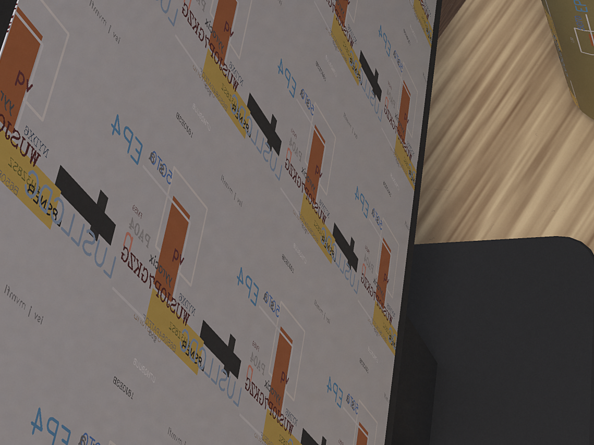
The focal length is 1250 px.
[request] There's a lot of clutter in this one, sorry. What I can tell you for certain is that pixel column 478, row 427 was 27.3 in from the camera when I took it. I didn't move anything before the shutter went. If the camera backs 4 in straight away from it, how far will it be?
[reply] 31.3 in
